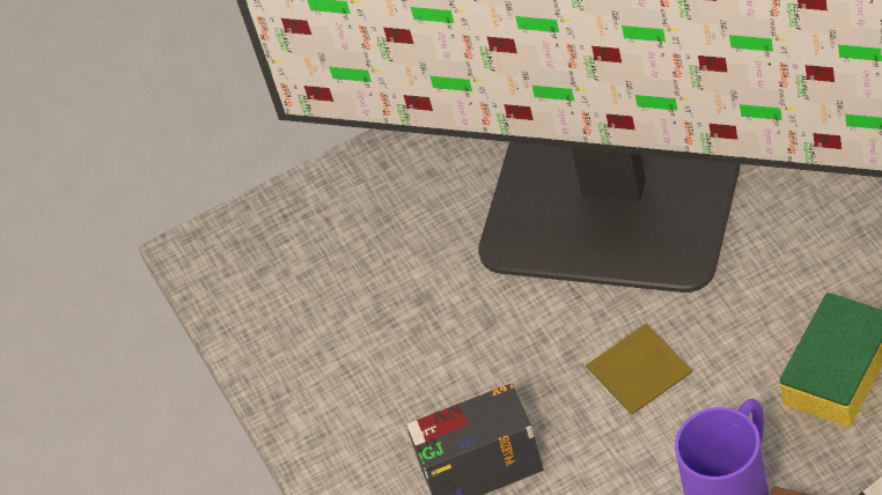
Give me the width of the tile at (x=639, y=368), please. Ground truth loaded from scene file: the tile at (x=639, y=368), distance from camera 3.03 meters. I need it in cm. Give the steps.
Depth ≈ 303.0 cm, as given
Endpoints: (608, 390), (669, 346)
Apparent size = √((669 - 608)² + (390 - 346)²) = 75 px
Focal length ≈ 2890 px
Physical size = depth · apparent size / focal length = 303.0 · 75 / 2890 = 7.9 cm
